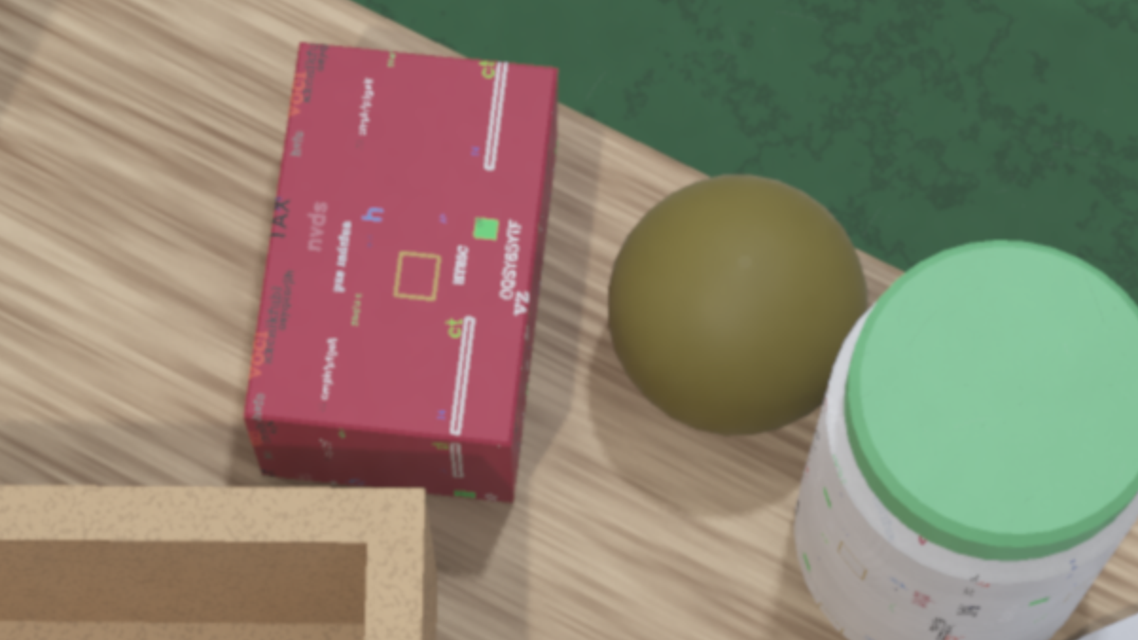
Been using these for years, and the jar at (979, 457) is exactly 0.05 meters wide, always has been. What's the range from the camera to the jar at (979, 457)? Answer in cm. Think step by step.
Actual size = 5.0 cm, as given
Endpoints: (835, 363), (1114, 549)
Size in pixels = √((1114 − 835)² + (549 − 363)²) = 335 px
Focal length ≈ 3110 px
Depth = focal length × actual size / size in pixels = 3110 × 5.0 / 335 = 46.4 cm
